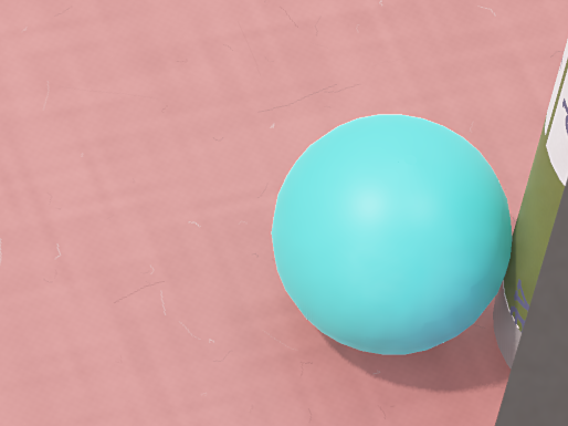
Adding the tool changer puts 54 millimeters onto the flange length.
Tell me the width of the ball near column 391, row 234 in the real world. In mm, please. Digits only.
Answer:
56
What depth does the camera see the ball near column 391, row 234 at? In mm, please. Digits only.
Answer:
967
